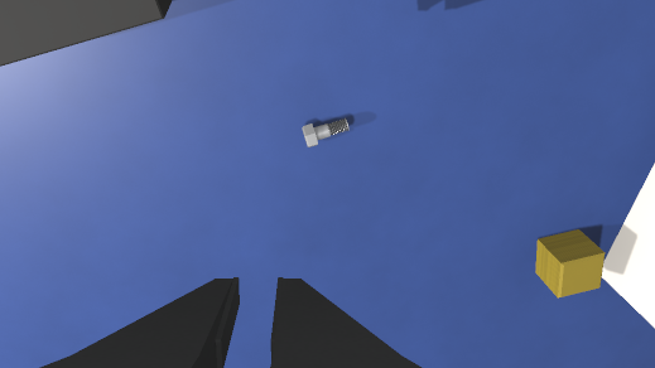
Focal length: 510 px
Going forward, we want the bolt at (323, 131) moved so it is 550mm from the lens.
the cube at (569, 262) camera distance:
355mm
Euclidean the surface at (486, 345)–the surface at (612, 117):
202mm
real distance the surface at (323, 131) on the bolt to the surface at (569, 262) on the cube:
194mm
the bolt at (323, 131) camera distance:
297mm
